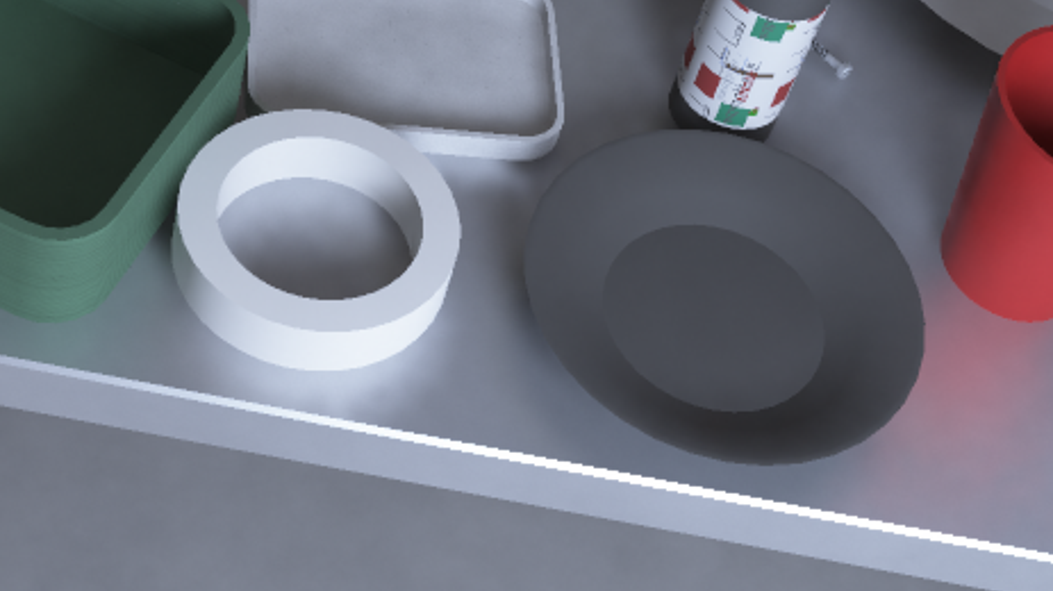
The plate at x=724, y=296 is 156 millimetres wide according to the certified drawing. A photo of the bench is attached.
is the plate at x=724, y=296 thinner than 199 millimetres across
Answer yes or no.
yes
